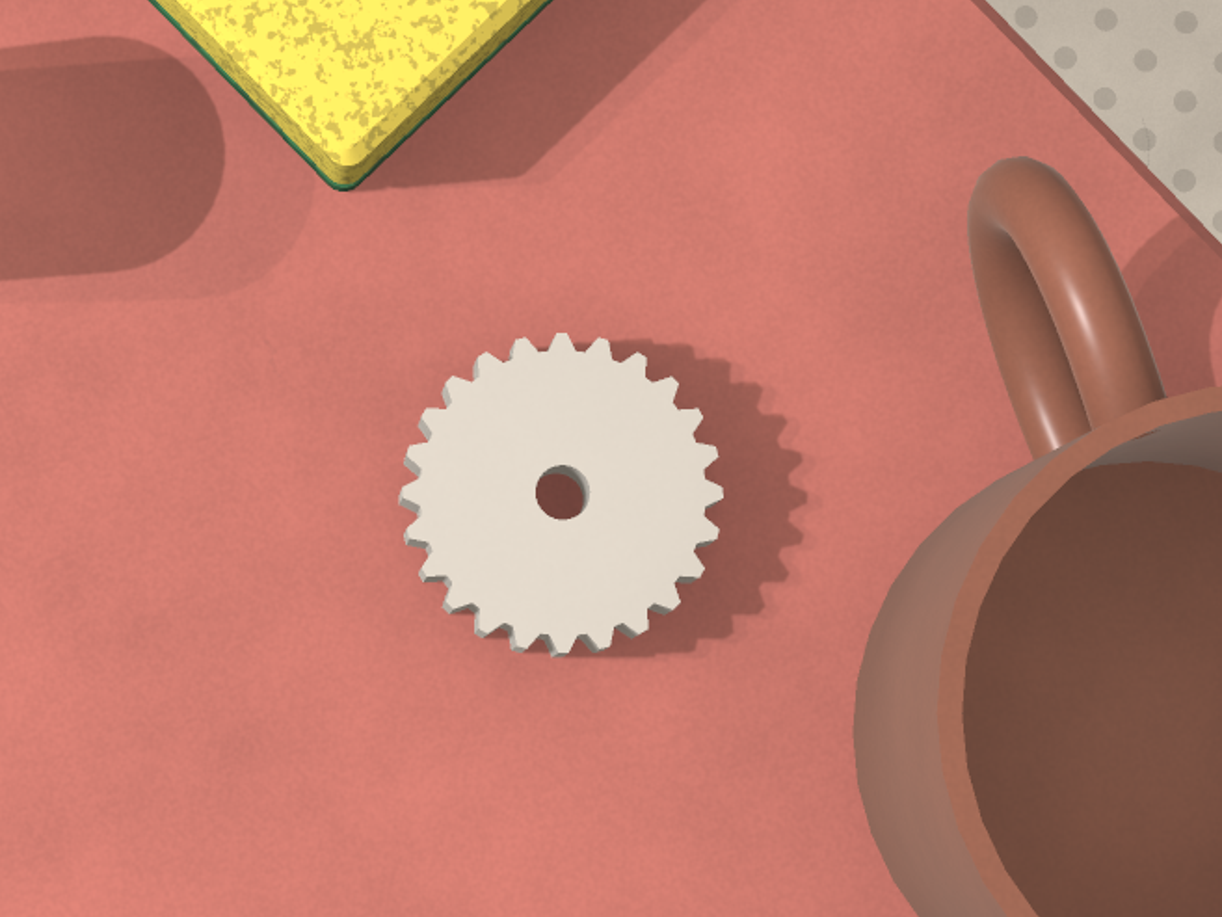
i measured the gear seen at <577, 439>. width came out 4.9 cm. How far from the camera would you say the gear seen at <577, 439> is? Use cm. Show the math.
Physical span = 4.9 cm (as stated)
Opposite edges: (446, 584), (673, 406)
Apparent span = √((673 - 446)² + (584 - 406)²) = 288 px
Focal length ≈ 4640 px
Depth = focal length × physical span / apparent span = 4640 × 4.9 / 288 = 78.9 cm
